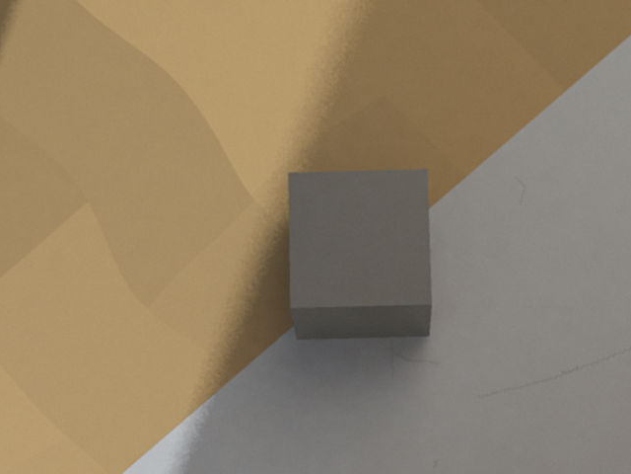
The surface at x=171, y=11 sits 27 in from the camera.
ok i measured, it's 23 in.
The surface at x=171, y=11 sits 23 in from the camera.
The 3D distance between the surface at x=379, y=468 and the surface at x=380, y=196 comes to 3 in.
